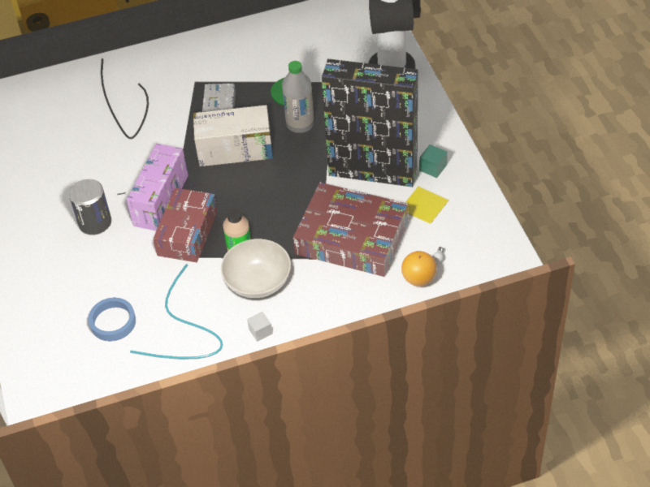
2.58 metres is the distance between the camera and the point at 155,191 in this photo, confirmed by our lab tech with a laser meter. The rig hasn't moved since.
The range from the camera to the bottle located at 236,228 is 2.51 metres.
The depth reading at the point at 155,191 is 2.58 metres.
